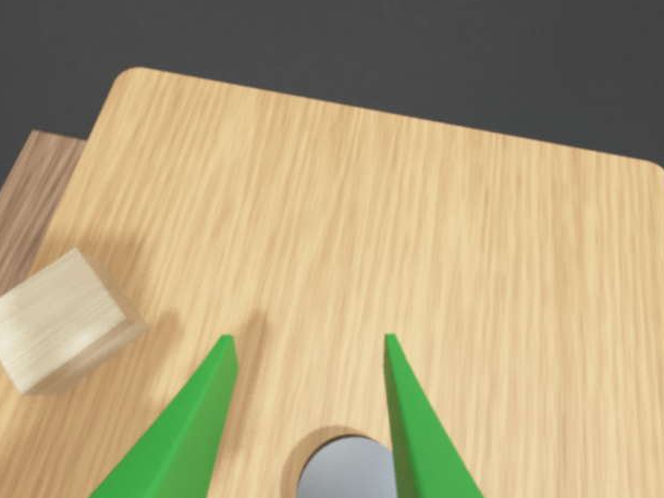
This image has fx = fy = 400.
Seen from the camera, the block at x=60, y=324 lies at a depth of 0.177 metres.
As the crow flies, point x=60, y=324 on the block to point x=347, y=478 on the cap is 0.144 metres.
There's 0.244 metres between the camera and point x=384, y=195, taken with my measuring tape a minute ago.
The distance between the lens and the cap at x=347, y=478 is 0.176 metres.
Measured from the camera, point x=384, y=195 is 0.244 metres away.
